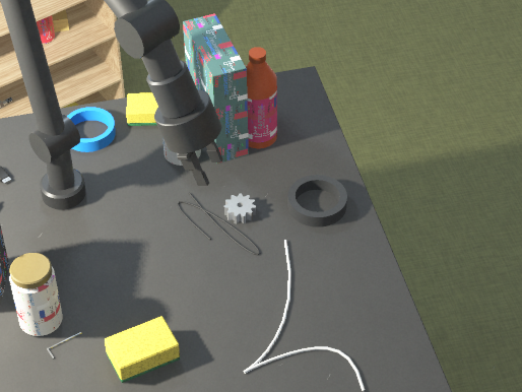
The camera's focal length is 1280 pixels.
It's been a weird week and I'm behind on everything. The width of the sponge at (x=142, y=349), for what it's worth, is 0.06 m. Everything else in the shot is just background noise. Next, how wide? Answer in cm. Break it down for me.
Physical size = 6.0 cm (as stated)
No estimate is needed, so the answer is 6.0 cm.
